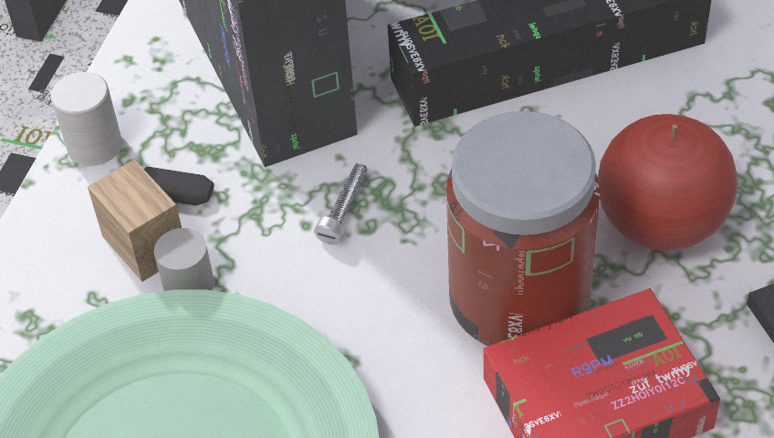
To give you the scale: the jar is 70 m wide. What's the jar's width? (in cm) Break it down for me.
70 m can't be right, so I'll go by the picture.
Distance from the camera ~ 75.1 cm
Edges: (447, 228), (596, 228)
Apparent size = 596 - 447 = 149 px
Focal length ~ 1590 px
Physical size = distance from the camera * apparent size / focal length = 75.1 * 149 / 1590 = 7.0 cm
